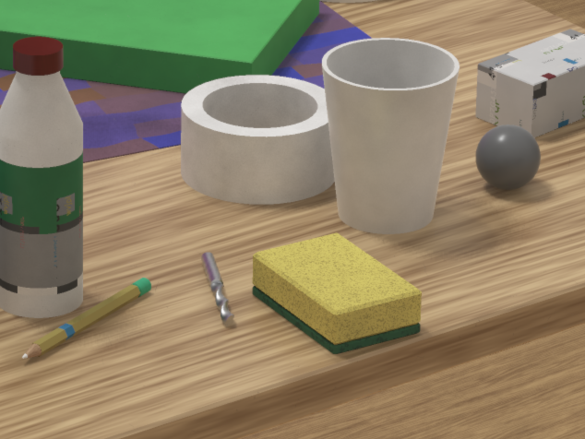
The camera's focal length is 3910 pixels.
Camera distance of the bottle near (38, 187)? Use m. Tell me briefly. It's 2.35 m away.
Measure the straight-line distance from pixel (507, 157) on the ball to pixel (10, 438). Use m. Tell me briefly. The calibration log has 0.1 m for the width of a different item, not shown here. Roughly 0.46 m in a straight line.
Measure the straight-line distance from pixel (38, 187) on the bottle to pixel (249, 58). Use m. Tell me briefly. Around 0.37 m.
